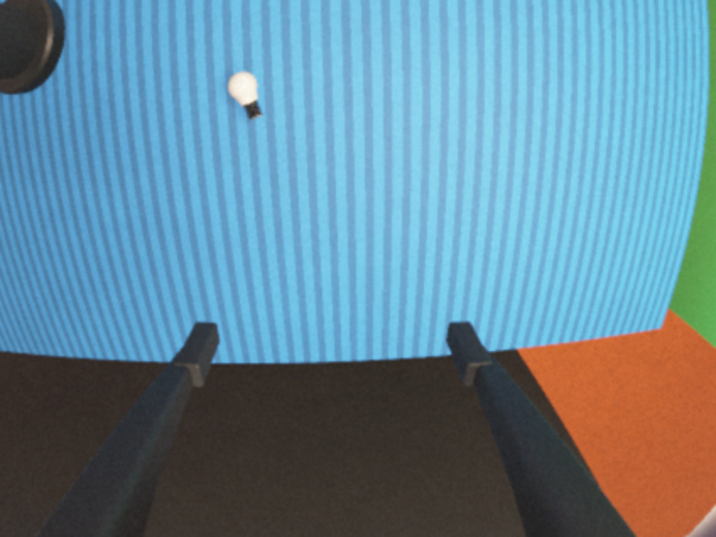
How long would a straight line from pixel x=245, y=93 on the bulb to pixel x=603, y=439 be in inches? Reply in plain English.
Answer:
The Euclidean distance from pixel x=245, y=93 on the bulb to pixel x=603, y=439 measures 90.7 inches.
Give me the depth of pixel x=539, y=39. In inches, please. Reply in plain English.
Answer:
The camera depth at pixel x=539, y=39 is 9.8 inches.
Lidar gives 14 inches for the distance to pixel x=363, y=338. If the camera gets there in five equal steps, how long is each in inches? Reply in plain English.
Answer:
It works out to 2.8 inches.
